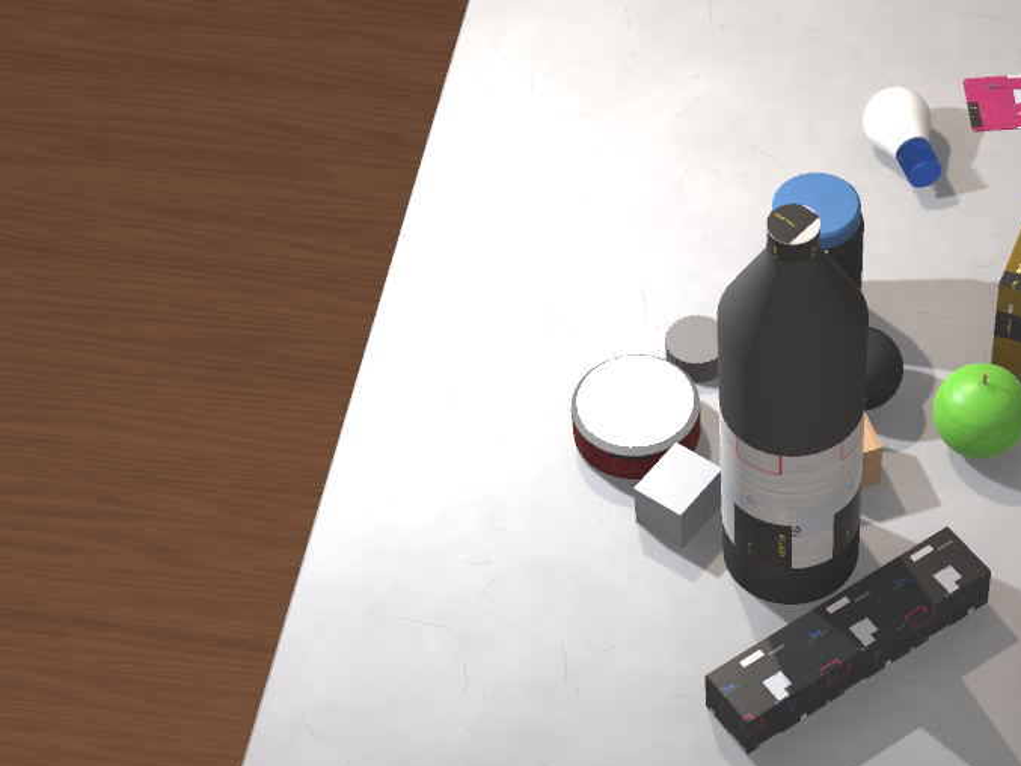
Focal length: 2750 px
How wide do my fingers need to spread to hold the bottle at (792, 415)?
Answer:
The width of the bottle at (792, 415) is 0.09 meters.
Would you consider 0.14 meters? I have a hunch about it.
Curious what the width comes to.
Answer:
The width of the bottle at (792, 415) is 0.09 meters.
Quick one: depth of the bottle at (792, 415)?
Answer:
The camera sees the bottle at (792, 415) at a depth of 1.6 meters.
